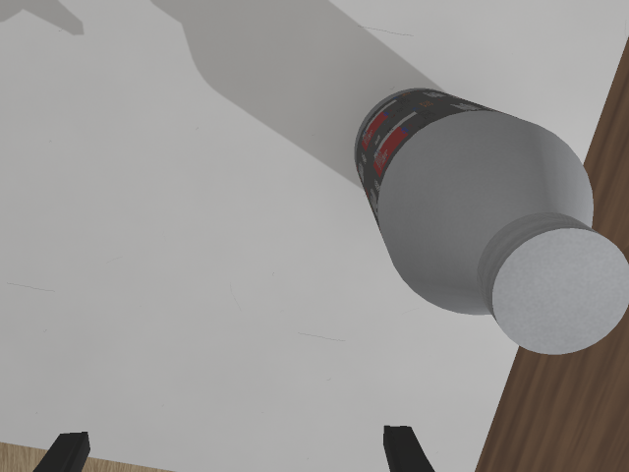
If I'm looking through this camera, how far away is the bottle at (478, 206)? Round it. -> Around 16 centimeters
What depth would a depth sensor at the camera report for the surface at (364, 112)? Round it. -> Around 31 centimeters
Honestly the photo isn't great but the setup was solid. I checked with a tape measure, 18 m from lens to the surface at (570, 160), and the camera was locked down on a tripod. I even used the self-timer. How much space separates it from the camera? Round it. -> I think there's been a mix-up: it looks like 18 centimeters, not 18 m.
